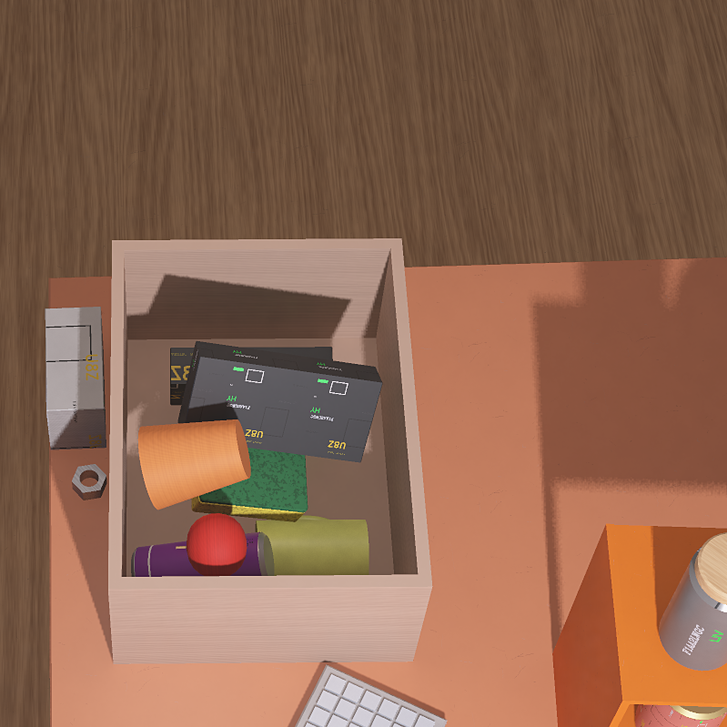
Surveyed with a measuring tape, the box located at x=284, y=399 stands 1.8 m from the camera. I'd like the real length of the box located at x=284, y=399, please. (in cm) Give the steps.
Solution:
Depth = 180.0 cm (as stated)
Edge pixels: (185, 388), (373, 415)
Apparent span = sqrt((373 - 185)^2 + (415 - 388)^2) = 190 px
Focal length ≈ 1880 px
Actual span = depth * apparent span / focal length = 180.0 * 190 / 1880 = 18.2 cm
